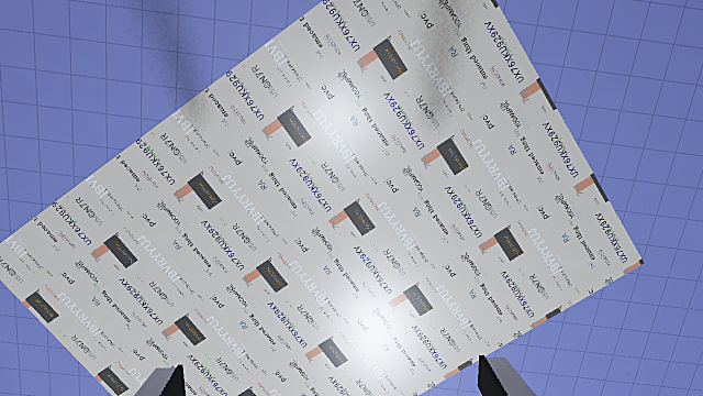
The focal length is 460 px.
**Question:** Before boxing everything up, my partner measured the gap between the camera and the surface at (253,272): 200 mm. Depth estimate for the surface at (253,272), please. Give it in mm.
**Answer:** 200 mm.

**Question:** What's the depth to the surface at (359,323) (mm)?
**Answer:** Roughly 207 mm.

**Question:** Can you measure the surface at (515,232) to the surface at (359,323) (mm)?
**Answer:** Roughly 80 mm.

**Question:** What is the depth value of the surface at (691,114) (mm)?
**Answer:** Roughly 184 mm.

